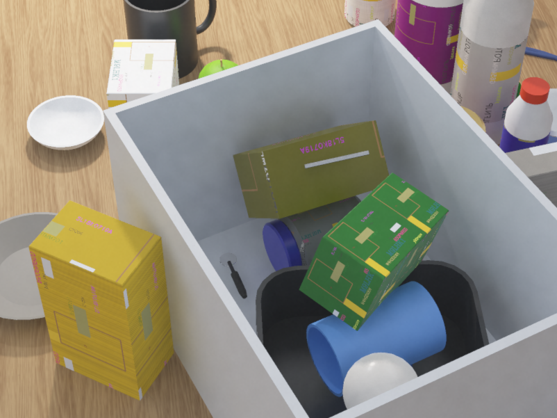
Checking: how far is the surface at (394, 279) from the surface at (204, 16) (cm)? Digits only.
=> 61.6
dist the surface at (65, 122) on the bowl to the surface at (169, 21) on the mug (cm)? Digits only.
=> 17.3
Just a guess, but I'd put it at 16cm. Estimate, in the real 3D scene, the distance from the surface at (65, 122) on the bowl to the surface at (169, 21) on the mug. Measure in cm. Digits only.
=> 17.3
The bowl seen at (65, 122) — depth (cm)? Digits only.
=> 138.8
